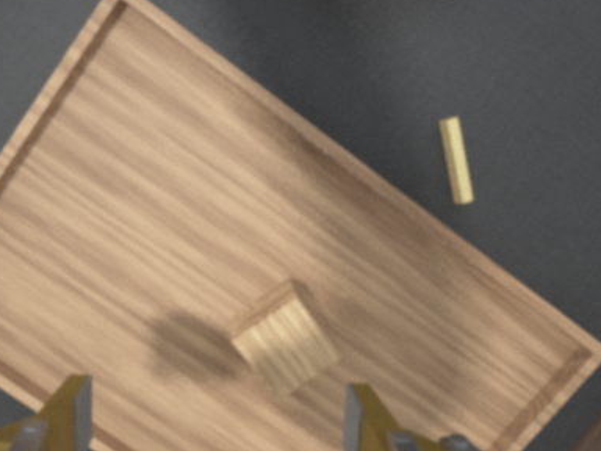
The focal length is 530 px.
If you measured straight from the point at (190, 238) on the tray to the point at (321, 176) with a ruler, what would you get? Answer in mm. I get 74 mm.
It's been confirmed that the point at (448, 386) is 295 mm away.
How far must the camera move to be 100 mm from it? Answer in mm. It works out to 195 mm.
